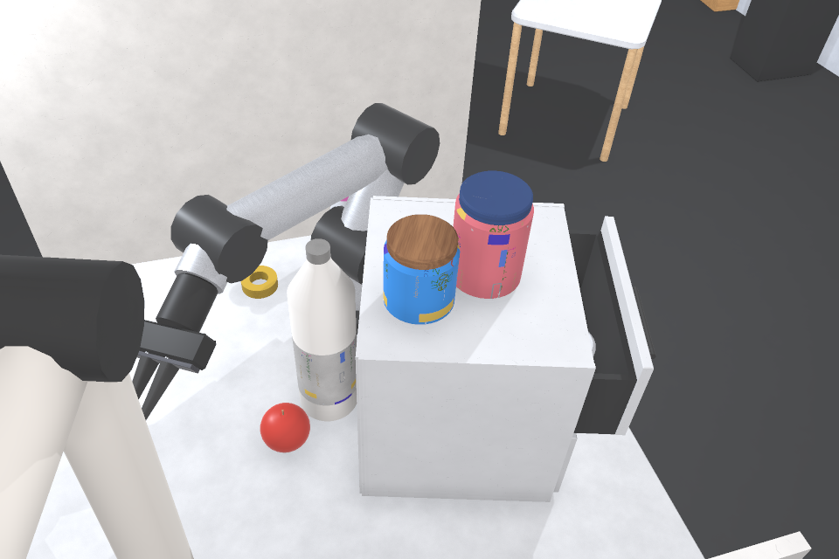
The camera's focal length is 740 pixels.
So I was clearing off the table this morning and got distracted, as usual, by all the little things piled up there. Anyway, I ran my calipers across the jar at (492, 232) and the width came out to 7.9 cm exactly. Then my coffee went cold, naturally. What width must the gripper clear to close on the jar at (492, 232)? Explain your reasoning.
Actual size ~ 7.9 cm, as given
So the width is 7.9 cm.
